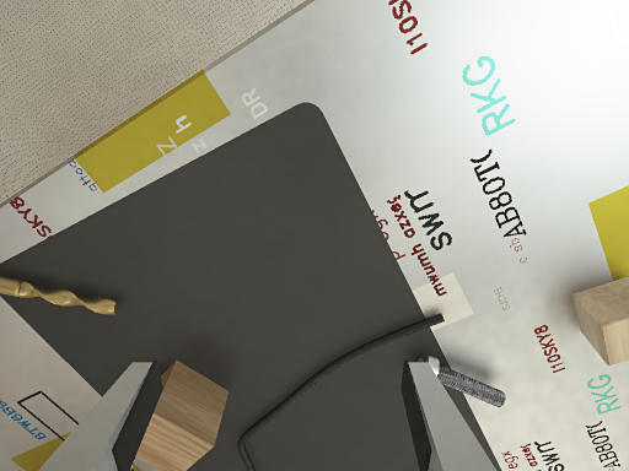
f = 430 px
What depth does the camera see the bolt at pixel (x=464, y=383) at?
roughly 25.1 centimeters
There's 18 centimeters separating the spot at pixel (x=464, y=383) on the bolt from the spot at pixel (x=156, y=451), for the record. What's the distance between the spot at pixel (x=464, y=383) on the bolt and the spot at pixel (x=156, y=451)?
18 centimeters
